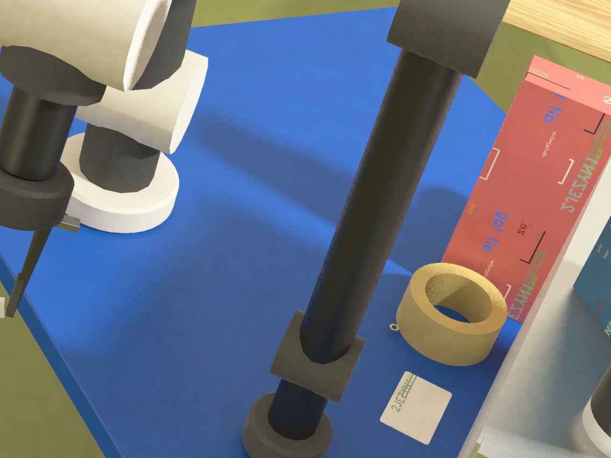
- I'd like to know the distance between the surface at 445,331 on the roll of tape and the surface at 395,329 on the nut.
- 7 centimetres
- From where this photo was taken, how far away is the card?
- 148 centimetres
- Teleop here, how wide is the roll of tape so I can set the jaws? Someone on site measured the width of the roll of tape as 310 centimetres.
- About 11 centimetres, going by the photo. Is 310 centimetres a typo?
